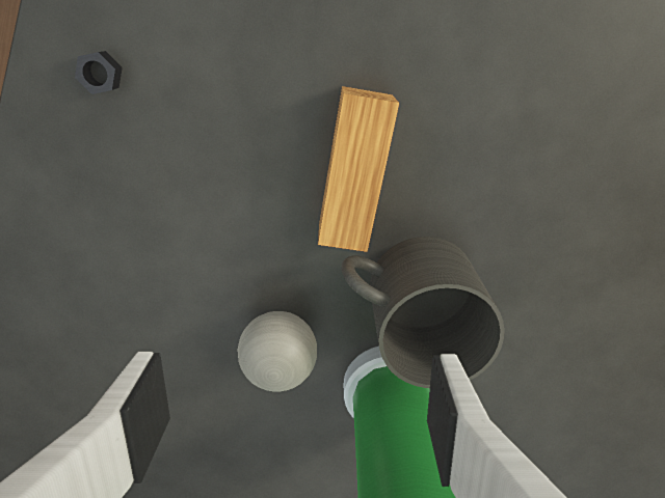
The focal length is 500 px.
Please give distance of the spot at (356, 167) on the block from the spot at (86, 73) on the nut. 202 mm.
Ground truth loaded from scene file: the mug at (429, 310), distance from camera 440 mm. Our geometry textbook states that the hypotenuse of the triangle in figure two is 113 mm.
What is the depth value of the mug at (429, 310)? 440 mm.
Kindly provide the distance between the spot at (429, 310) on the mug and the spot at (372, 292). 105 mm.
